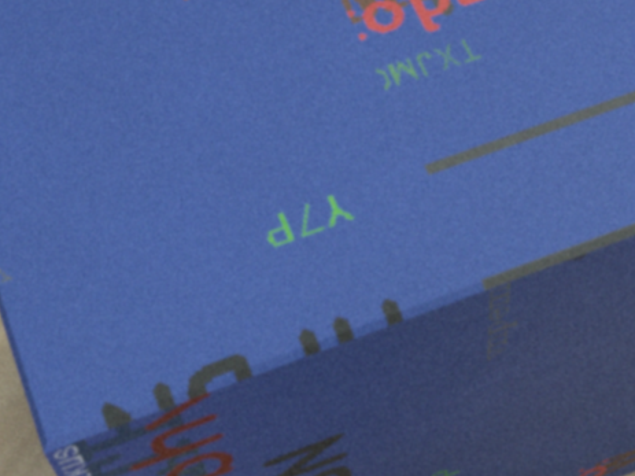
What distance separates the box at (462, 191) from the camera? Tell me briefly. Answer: Depth: 6.9 inches.
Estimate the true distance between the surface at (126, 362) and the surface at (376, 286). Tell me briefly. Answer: Somewhere around 1.1 inches.
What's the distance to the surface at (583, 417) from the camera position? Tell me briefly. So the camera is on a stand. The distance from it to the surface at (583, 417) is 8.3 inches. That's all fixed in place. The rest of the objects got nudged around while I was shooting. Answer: It's 8.3 inches.
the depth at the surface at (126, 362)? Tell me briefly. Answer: That's 6.6 inches.
